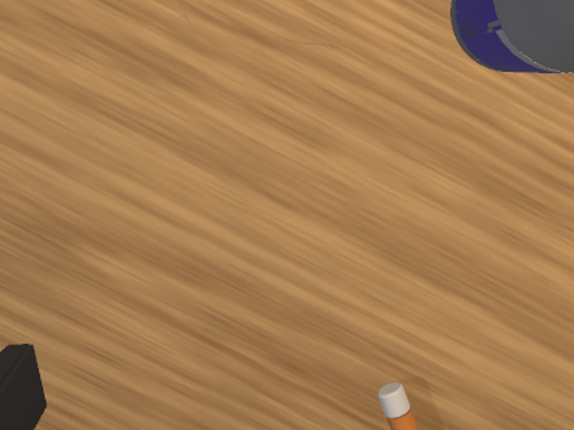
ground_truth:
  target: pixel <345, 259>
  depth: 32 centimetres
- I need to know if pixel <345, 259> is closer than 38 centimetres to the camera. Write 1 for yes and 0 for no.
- 1
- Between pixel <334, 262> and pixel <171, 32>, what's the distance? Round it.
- 13 centimetres
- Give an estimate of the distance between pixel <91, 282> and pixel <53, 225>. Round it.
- It comes to 3 centimetres.
